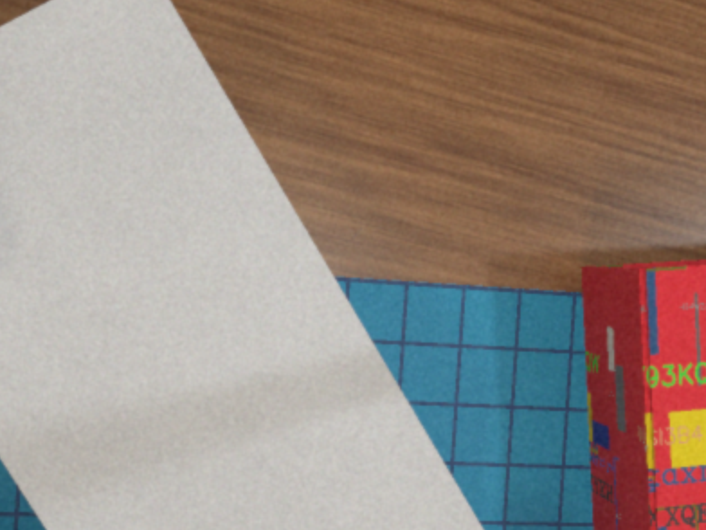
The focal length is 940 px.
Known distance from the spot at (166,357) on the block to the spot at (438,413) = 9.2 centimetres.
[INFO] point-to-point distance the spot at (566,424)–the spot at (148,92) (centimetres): 14.8
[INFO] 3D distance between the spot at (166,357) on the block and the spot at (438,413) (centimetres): 9.2
